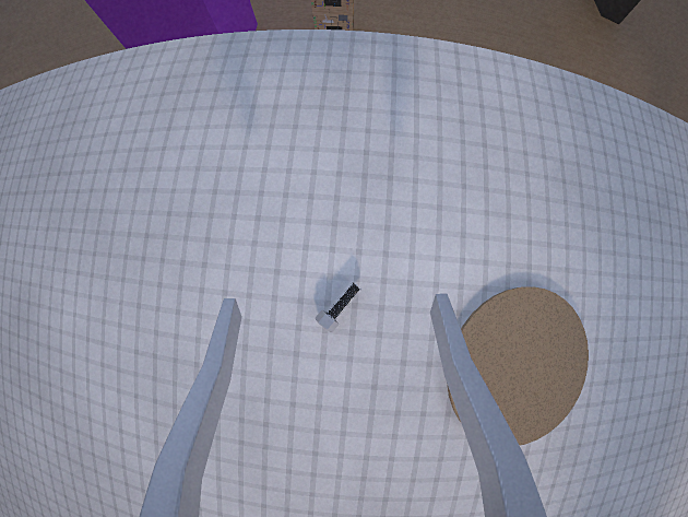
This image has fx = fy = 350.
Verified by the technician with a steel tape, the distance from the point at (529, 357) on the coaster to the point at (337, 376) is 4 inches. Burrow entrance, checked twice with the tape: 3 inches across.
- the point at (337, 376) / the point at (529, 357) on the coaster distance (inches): 4
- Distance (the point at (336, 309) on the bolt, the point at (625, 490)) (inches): 10
